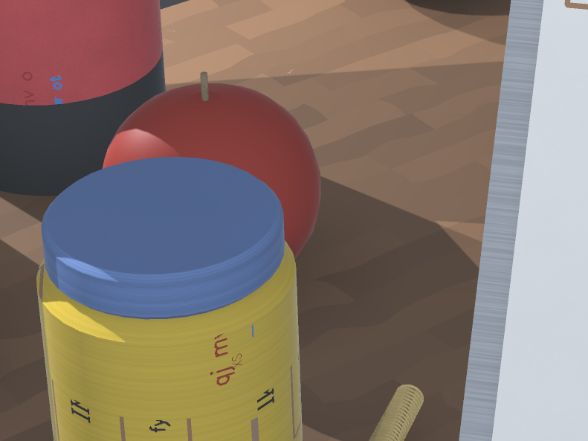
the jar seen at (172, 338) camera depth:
25 inches
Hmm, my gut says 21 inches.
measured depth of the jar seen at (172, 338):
25 inches
